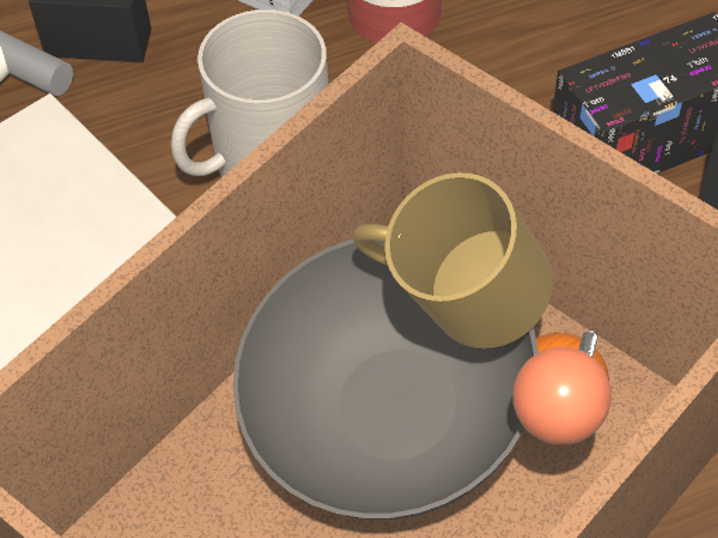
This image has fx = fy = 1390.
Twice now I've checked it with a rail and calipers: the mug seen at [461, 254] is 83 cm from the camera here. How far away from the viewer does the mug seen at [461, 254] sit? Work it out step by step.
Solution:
Depth = 83.0 cm (as stated)
Answer: 83.0 cm
